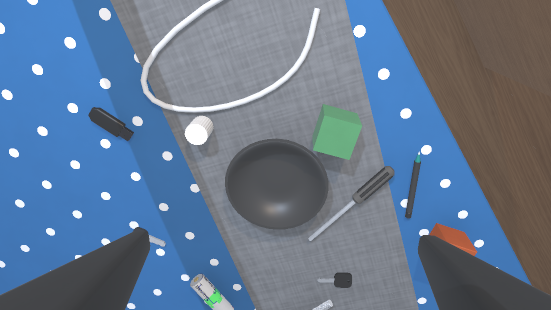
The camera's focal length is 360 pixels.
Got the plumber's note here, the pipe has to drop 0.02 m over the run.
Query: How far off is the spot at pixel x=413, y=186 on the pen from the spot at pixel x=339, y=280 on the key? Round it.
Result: Approx. 0.16 m.
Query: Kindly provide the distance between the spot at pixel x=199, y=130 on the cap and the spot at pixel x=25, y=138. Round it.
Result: Approx. 0.21 m.
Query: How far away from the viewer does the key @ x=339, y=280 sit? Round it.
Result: Approx. 0.48 m.
